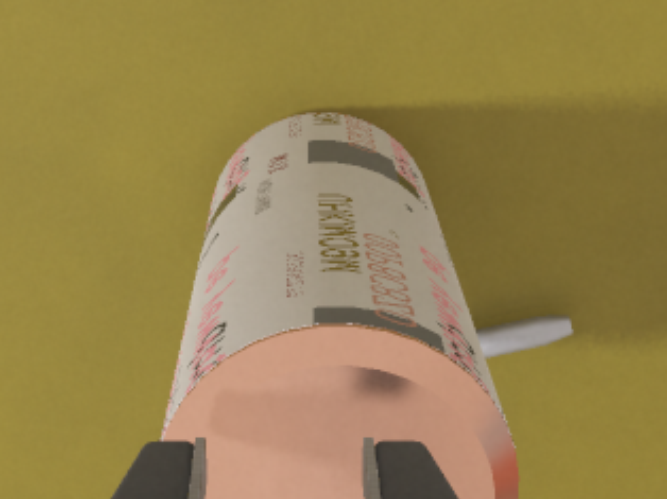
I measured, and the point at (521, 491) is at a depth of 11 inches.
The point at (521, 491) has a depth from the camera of 11 inches.
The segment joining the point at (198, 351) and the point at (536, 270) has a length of 5 inches.
